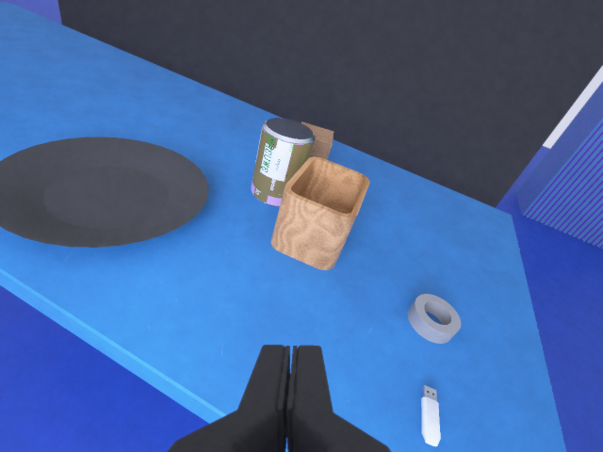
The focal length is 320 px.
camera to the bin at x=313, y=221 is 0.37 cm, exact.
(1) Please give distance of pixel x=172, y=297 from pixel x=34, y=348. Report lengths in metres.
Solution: 0.779 metres
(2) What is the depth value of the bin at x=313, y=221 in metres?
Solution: I think there's been a mix-up: it looks like 0.367 metres, not 0.37 cm.
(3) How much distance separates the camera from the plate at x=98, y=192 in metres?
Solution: 0.403 metres
